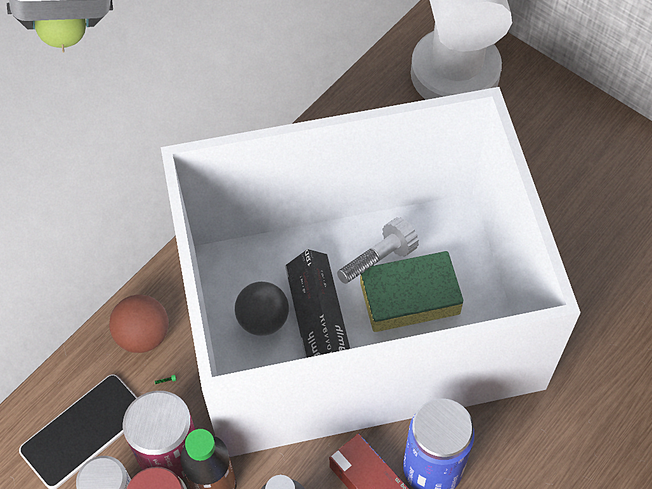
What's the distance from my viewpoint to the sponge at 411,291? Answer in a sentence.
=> In camera coordinates, the sponge at 411,291 has a depth of 1.368 meters.
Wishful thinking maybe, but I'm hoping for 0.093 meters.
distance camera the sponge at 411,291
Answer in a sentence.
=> The z-distance from the camera to the sponge at 411,291 is 1.368 meters.
